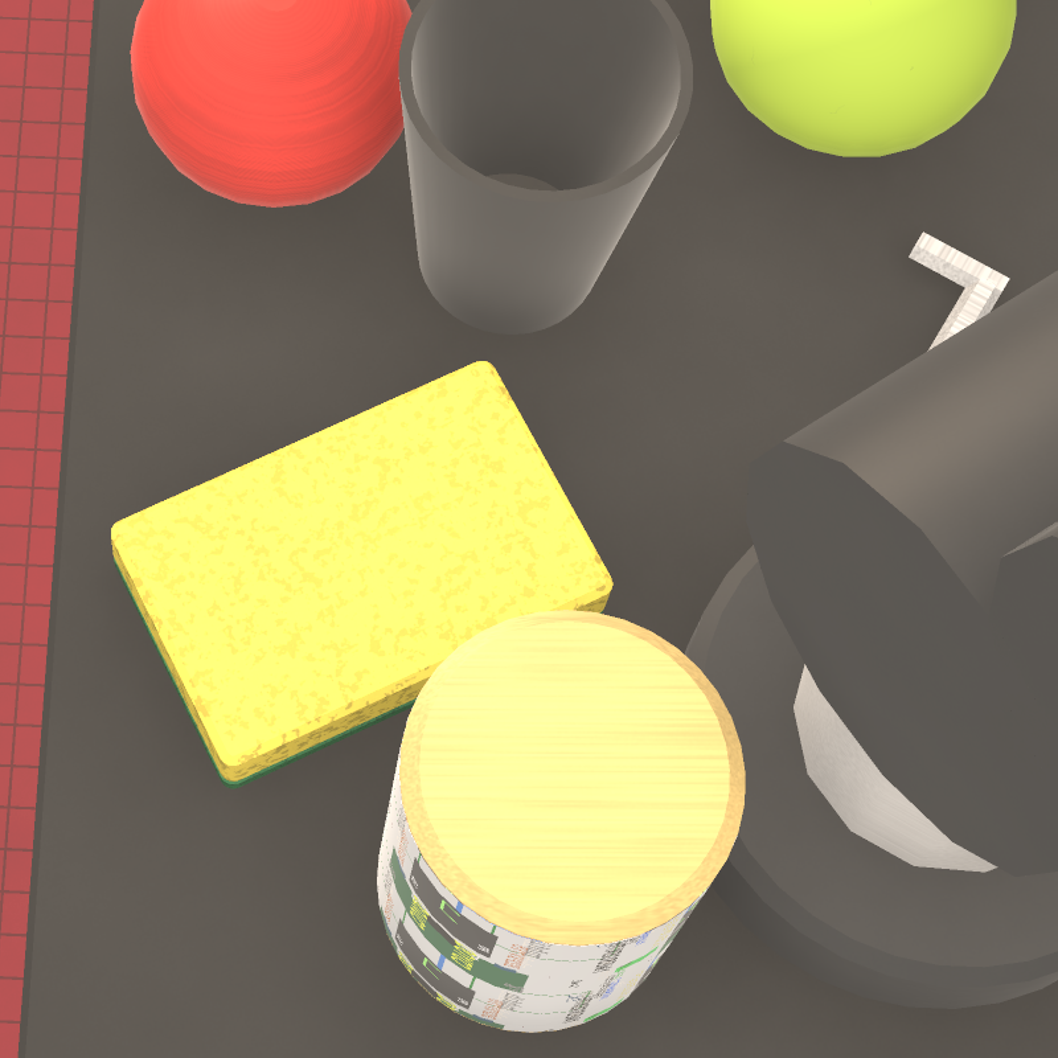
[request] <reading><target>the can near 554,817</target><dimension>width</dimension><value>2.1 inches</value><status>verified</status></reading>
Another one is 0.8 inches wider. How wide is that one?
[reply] 2.9 inches
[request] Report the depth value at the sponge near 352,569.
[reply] roughly 20.6 inches
